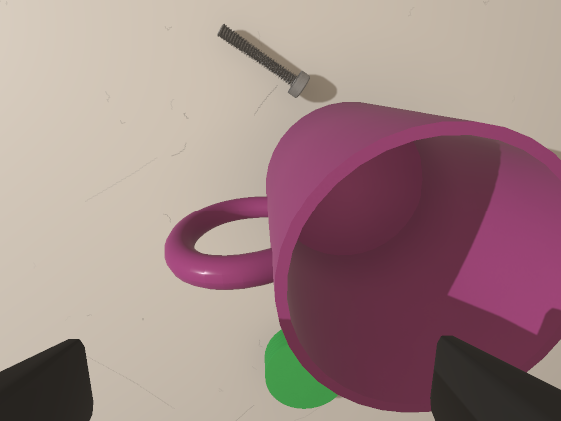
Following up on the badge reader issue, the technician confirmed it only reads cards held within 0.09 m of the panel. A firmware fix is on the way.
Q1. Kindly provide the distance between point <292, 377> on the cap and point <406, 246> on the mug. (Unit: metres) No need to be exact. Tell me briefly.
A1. ~0.09 m

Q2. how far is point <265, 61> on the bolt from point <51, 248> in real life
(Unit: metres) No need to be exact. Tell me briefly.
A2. About 0.14 m, straight-line.

